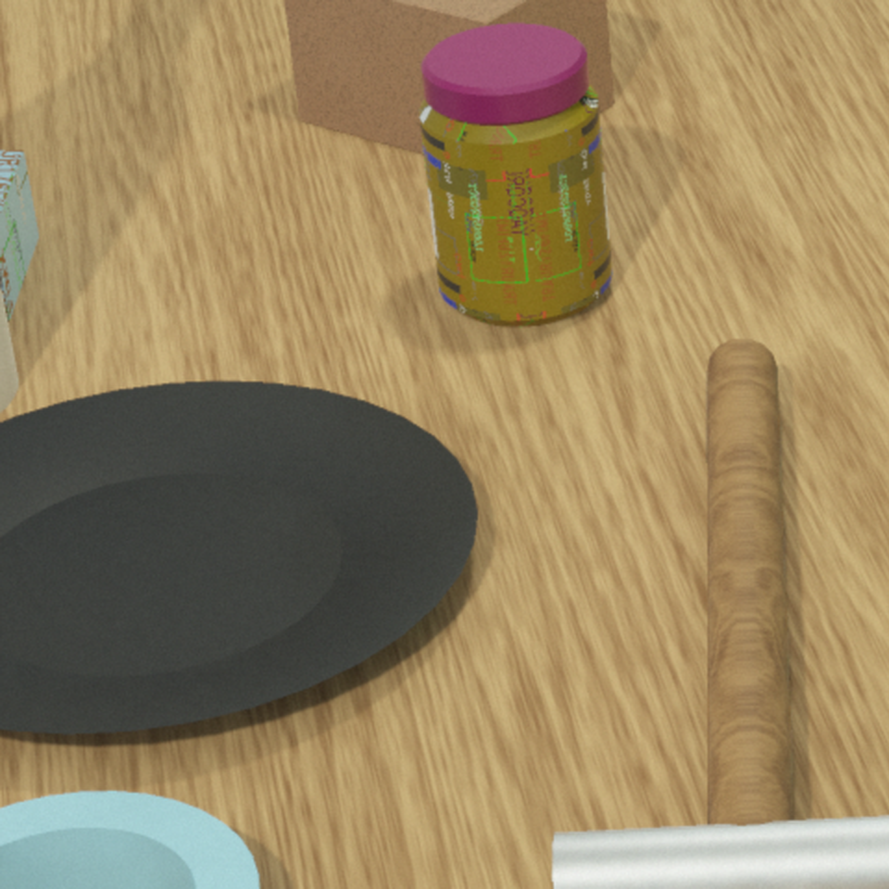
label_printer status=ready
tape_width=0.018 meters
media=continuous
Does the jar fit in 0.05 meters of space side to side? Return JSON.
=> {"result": false}
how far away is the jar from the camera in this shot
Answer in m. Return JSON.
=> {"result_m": 1.234}
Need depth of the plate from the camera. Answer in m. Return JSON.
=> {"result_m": 1.141}
